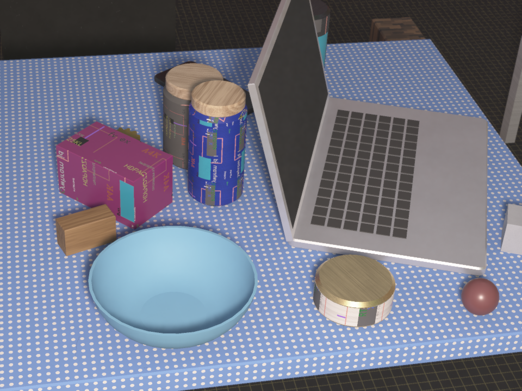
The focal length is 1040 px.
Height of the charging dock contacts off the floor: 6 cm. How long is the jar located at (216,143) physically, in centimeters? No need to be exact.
15 cm
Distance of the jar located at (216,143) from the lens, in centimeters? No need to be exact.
118 cm
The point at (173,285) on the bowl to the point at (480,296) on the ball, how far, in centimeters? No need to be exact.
32 cm
